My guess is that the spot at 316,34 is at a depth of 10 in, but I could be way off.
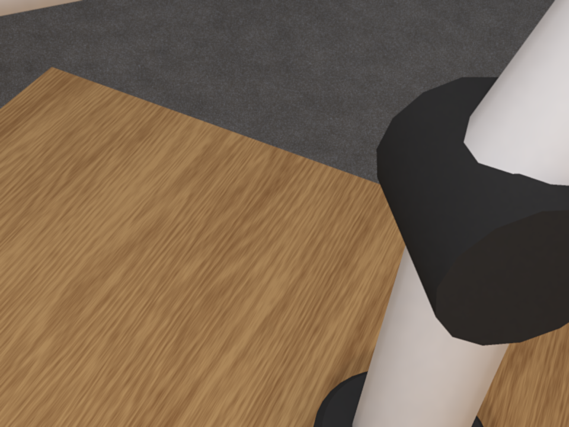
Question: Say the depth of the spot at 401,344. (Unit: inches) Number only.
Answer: 14.5

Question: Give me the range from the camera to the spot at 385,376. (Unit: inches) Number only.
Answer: 15.2

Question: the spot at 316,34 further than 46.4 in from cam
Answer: Yes

